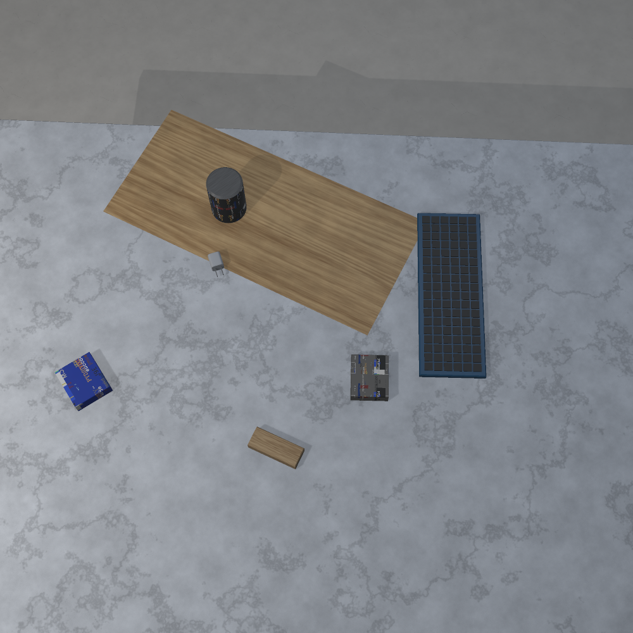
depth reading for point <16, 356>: 1.9 metres
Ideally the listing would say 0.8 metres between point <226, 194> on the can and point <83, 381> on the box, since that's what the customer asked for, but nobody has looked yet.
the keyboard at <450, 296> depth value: 1.9 metres
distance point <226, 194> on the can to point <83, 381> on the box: 0.5 metres
